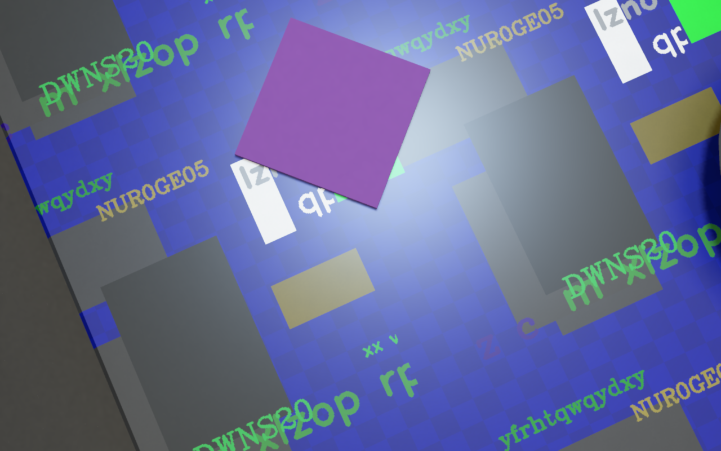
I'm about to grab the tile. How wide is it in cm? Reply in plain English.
It's about 6.4 centimeters across.
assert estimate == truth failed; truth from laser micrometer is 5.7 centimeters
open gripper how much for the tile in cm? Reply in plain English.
5.7 centimeters
